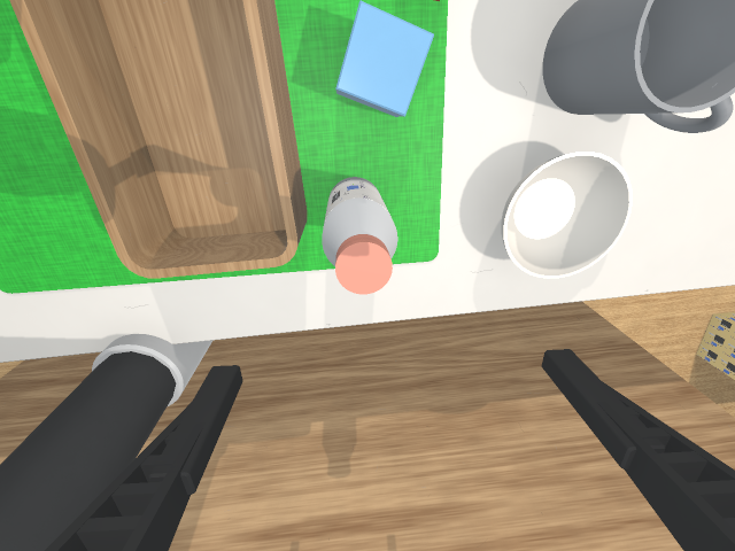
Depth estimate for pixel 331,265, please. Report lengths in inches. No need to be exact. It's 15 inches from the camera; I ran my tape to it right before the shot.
15 inches.

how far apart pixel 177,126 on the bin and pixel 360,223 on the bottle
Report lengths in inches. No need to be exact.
Around 9 inches.

